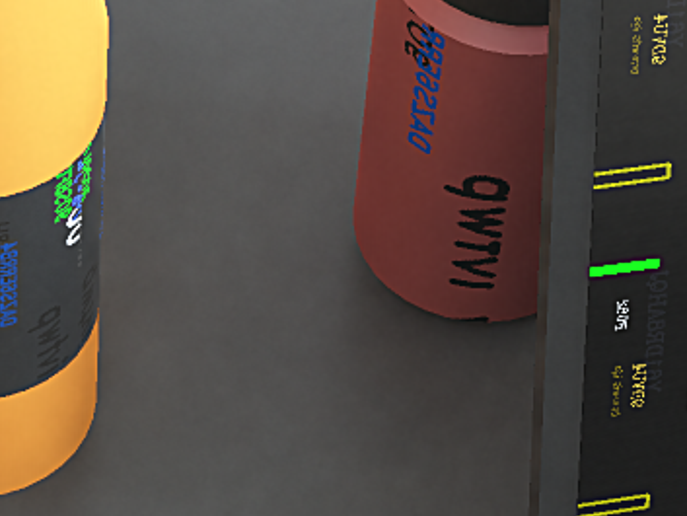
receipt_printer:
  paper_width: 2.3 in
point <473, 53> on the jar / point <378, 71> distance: 1.7 in
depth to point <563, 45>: 34.4 in
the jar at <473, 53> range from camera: 37.3 in
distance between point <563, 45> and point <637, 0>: 0.7 in
